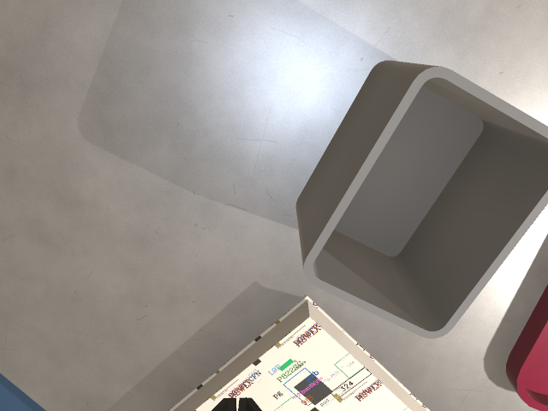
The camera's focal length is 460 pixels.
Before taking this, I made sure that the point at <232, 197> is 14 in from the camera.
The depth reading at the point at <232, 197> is 14 in.
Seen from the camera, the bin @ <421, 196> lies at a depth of 13.8 in.
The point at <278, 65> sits 12.7 in from the camera.
